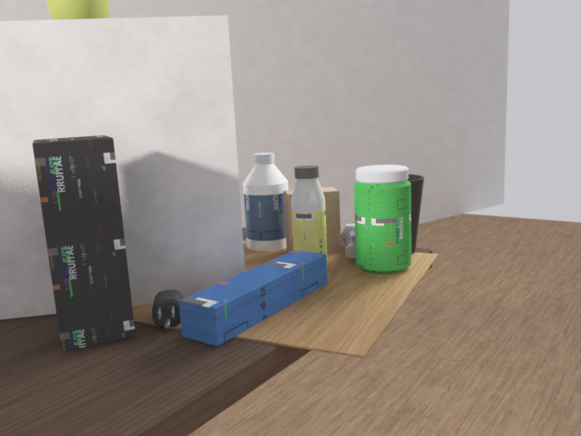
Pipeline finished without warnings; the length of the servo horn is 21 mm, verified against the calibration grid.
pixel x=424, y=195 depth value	4846 mm
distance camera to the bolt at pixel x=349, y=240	762 mm
